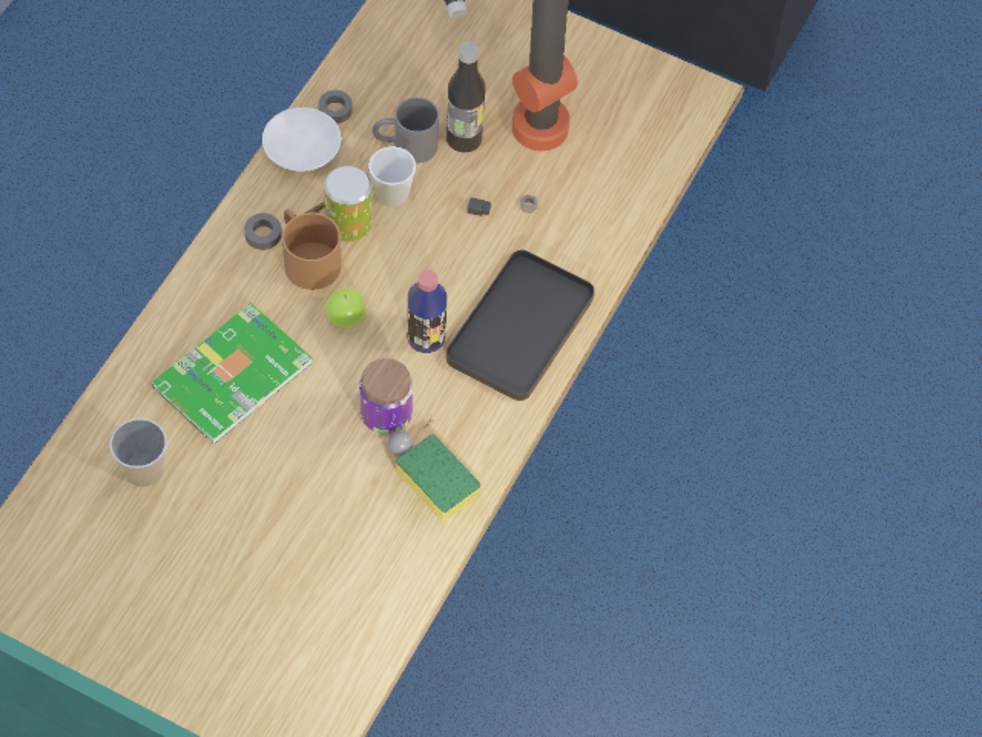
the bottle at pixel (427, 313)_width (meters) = 0.06
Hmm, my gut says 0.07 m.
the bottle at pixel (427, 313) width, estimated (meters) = 0.06
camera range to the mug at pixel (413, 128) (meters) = 3.69
